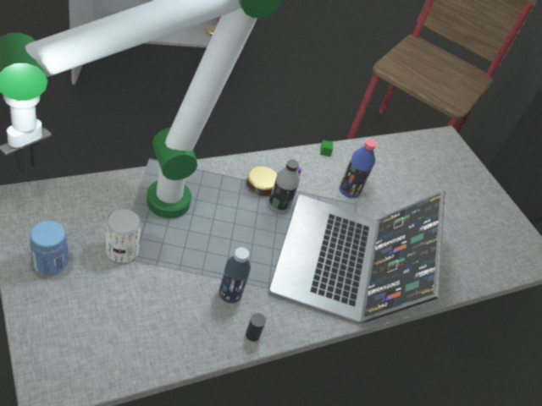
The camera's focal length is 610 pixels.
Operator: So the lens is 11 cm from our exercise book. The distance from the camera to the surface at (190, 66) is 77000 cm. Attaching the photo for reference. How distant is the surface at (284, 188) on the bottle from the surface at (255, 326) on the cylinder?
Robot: 39 cm.
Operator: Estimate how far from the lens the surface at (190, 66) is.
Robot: That 77000 cm doesn't fit this picture. I'd estimate 308 cm.
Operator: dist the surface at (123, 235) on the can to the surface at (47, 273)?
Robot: 19 cm.
